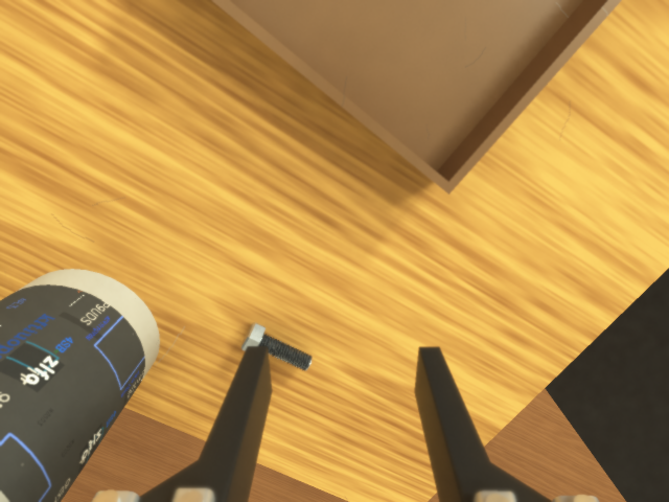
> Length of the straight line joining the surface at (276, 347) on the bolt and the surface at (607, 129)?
158 millimetres.
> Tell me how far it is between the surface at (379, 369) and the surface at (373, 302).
37 millimetres.
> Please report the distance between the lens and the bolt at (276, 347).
171 millimetres.
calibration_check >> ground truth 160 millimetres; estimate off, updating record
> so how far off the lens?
160 millimetres.
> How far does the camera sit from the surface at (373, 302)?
161 millimetres.
